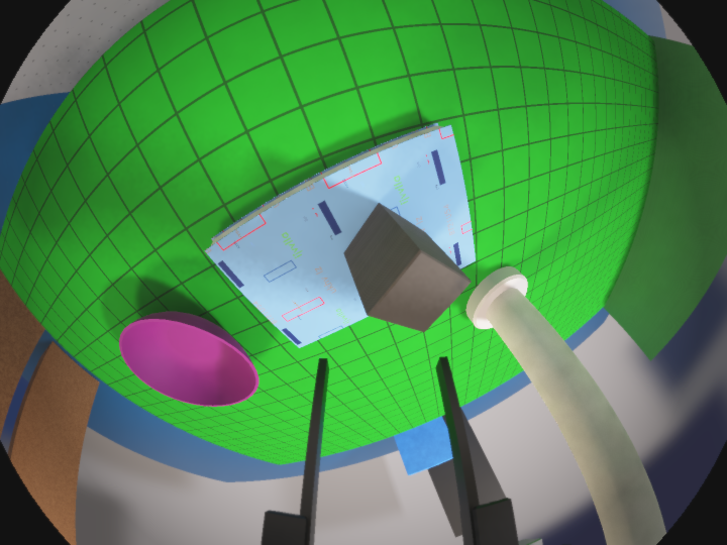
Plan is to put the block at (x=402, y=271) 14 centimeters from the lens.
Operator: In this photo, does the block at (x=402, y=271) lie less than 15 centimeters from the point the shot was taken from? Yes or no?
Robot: Yes.
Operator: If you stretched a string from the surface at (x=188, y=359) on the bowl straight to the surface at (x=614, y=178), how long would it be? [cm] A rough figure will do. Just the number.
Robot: 65
